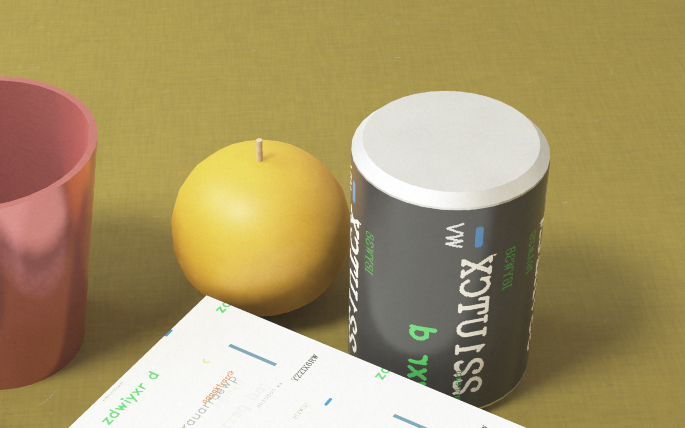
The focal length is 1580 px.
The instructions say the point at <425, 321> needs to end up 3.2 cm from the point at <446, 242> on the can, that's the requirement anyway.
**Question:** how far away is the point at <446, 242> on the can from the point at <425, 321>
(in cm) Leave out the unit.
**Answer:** 3.9

